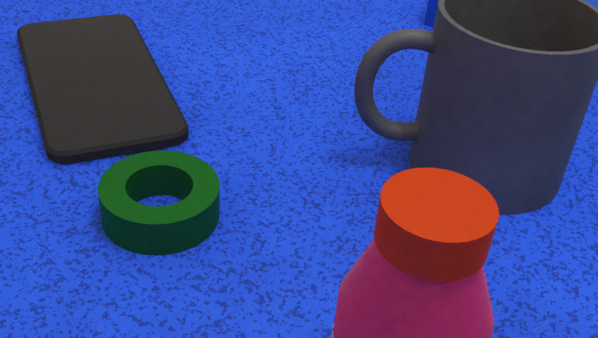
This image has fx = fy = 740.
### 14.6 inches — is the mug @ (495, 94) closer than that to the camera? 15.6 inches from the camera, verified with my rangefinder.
No.

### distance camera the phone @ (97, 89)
19.9 inches.

